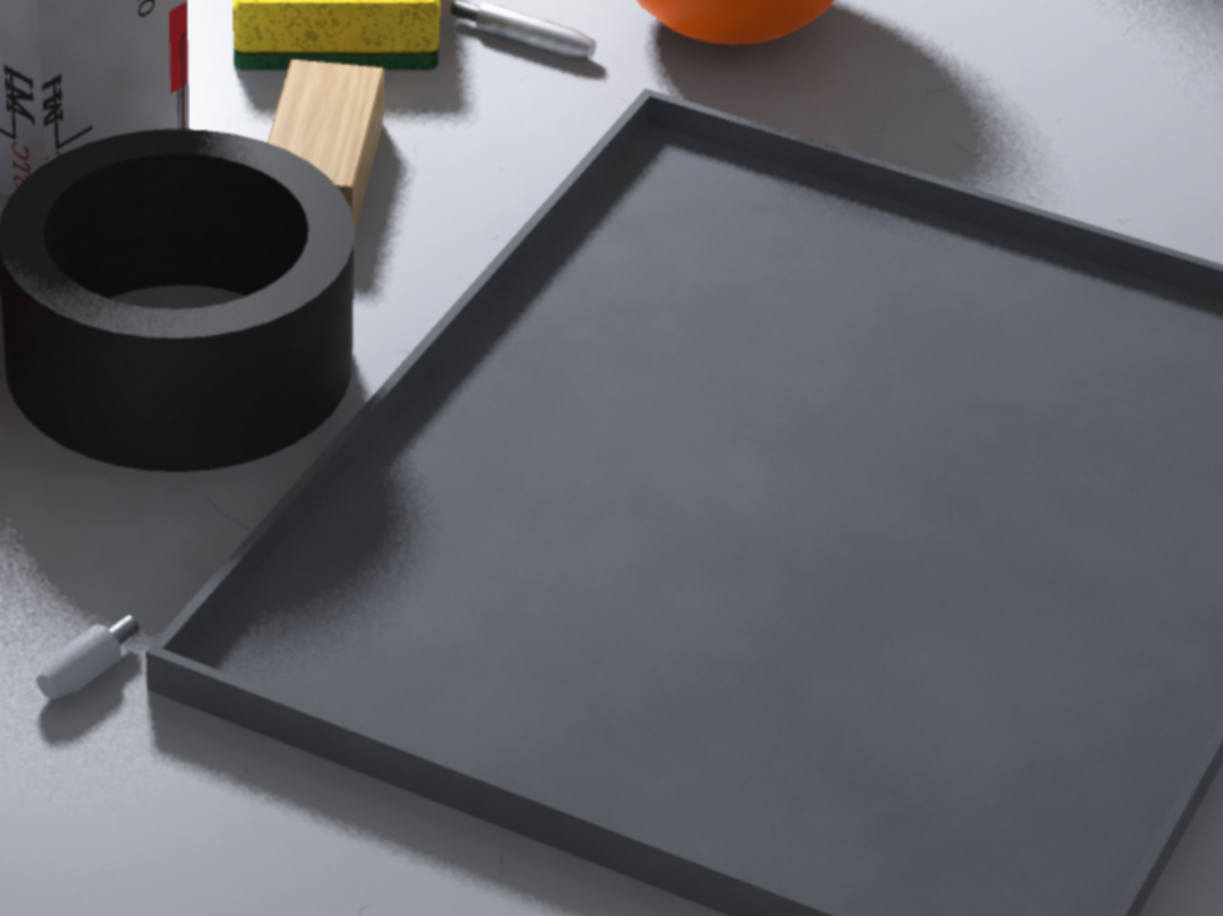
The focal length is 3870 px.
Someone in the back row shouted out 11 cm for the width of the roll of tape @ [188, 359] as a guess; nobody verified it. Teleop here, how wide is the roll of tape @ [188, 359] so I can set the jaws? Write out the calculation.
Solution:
Depth ≈ 109.8 cm
Edge pixels: (2, 300), (353, 300)
Size in pixels = 353 - 2 = 351 px
Physical size = depth × size in pixels / focal length = 109.8 × 351 / 3870 = 10.0 cm
